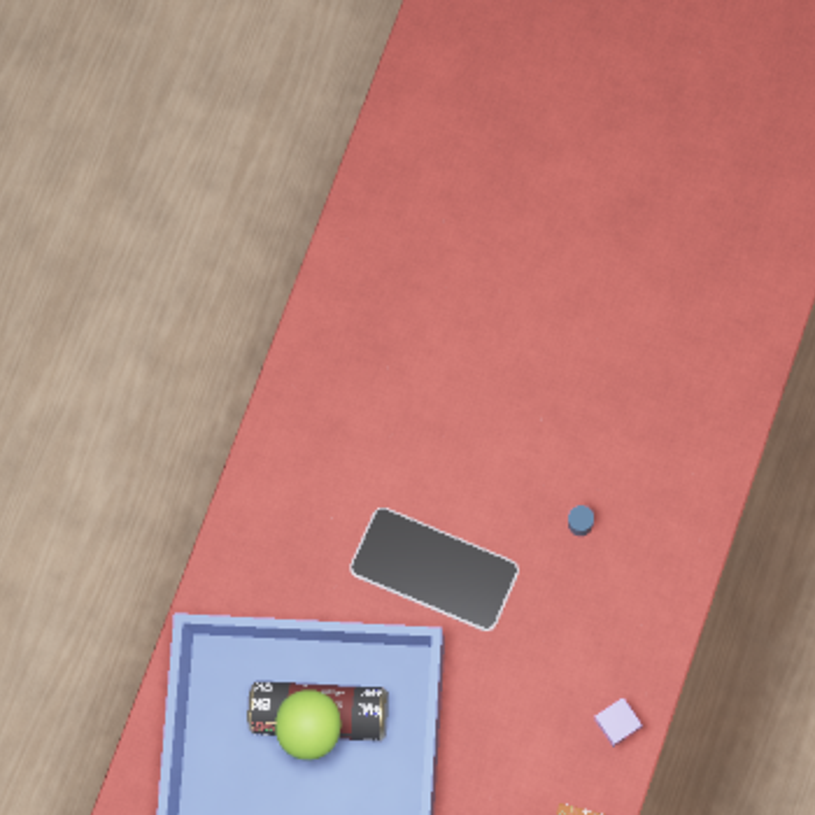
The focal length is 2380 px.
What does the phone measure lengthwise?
16 centimeters

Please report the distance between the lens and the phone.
239 centimeters

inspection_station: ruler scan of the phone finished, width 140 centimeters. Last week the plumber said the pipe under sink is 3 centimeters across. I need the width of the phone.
It looks closer to 8 centimeters, so I'd double-check that 140 centimeters.

